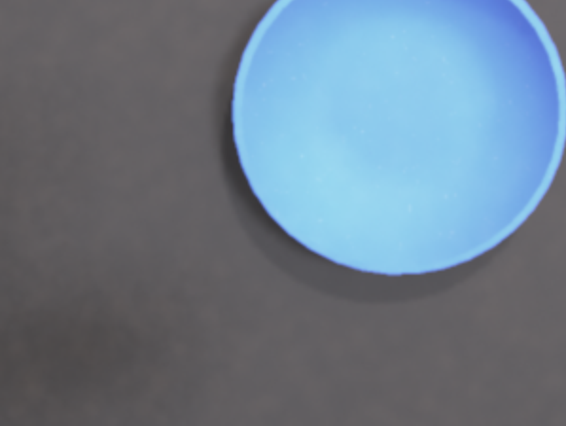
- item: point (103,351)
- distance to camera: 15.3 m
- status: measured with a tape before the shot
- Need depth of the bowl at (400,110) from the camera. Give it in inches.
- 13 inches
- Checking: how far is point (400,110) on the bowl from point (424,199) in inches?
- 1.5 inches
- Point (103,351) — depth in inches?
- It looks closer to 15.3 inches, so I'd double-check that 15.3 m.
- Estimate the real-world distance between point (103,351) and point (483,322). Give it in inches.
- 6.8 inches
